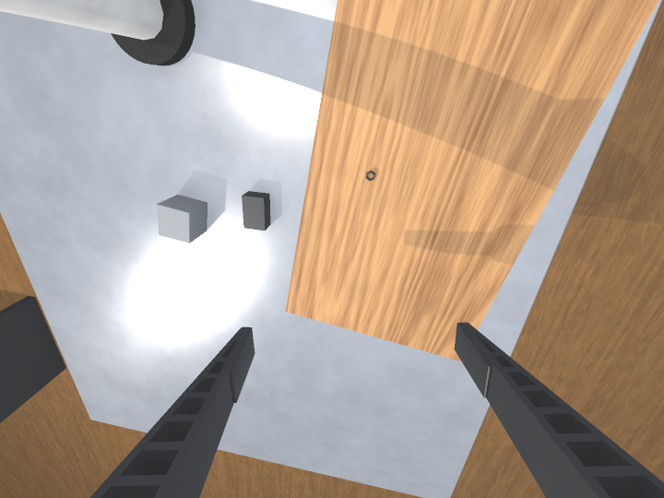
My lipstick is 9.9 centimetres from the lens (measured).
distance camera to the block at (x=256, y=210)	37.7 centimetres
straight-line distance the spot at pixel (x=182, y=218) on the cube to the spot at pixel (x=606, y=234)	141.4 centimetres
